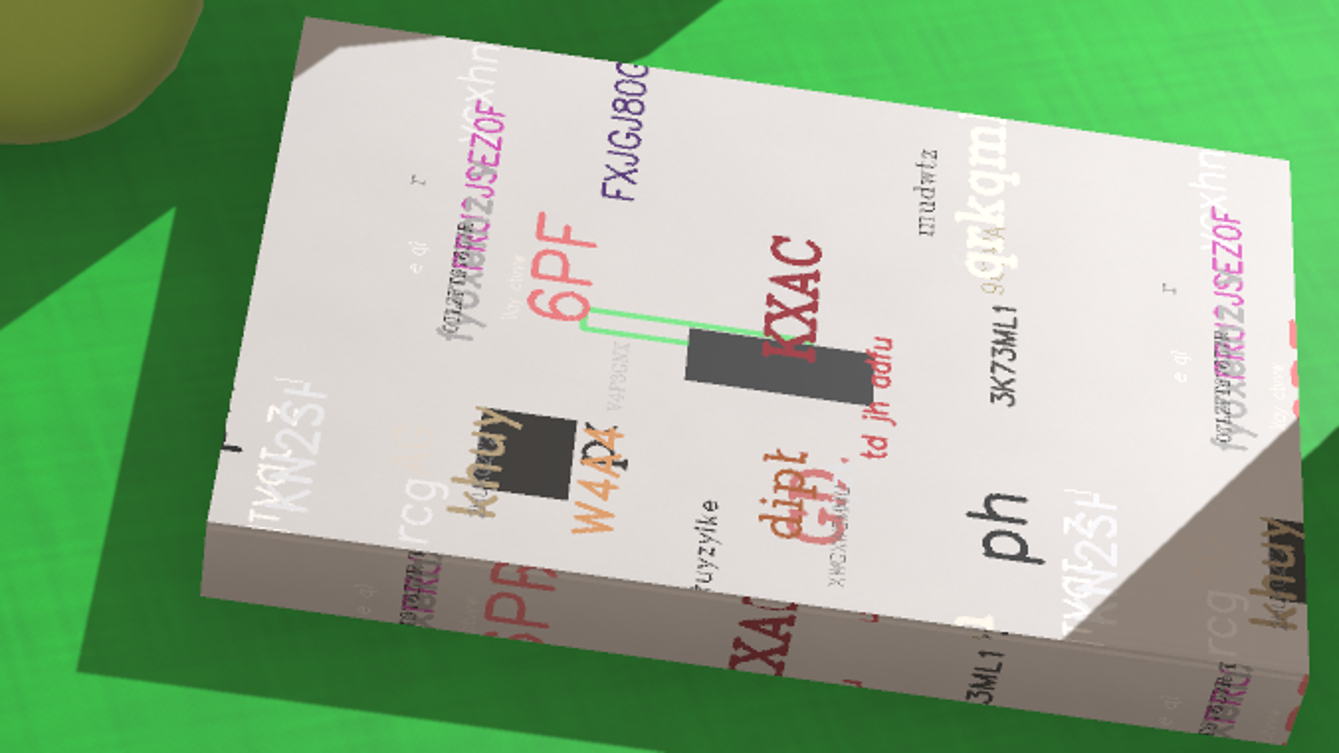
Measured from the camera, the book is 84 cm away.
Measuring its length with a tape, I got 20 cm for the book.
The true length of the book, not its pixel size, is 20 cm.
